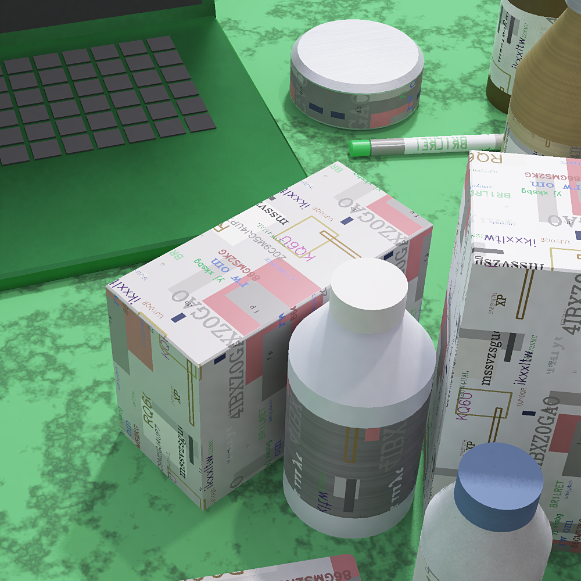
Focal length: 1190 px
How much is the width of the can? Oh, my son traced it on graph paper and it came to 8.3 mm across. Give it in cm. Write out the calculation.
8.3 mm can't be right, so I'll go by the picture.
Distance from the camera: about 74.6 cm
Edges: (290, 73), (421, 77)
Size in the image = sqrt((421 - 290)^2 + (77 - 73)^2) = 131 px
True size = distance from the camera * size in the image / focal length = 74.6 * 131 / 1190 = 8.2 cm
